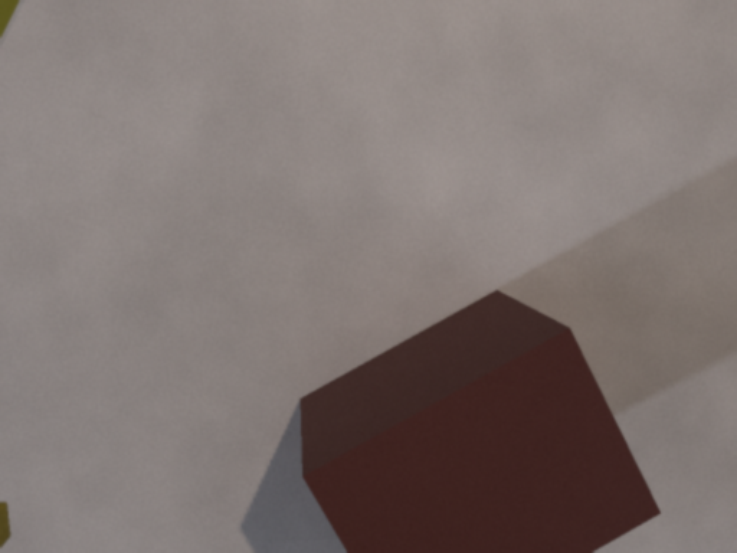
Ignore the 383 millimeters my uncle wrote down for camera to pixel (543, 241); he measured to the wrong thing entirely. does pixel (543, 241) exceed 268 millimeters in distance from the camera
no
